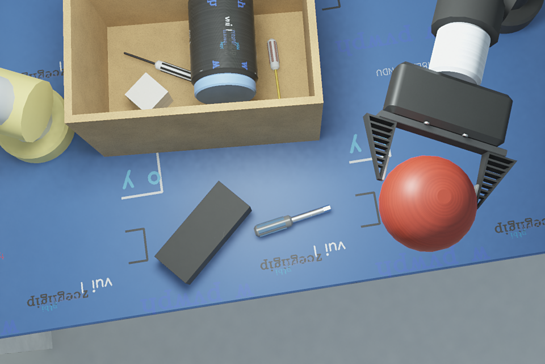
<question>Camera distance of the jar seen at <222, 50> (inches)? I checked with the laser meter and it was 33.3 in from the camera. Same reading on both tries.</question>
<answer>33.3 in</answer>
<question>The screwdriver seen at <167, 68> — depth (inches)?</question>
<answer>38.8 in</answer>
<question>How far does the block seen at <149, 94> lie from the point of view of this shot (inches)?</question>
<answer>37.4 in</answer>
